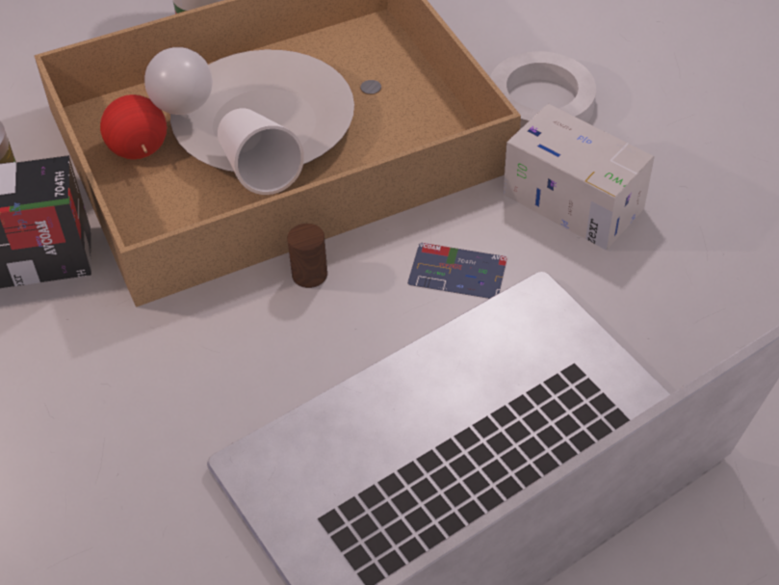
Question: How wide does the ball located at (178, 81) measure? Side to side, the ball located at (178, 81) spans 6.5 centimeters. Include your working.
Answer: Physical size = 6.5 cm (given)
So the width is 6.5 cm.
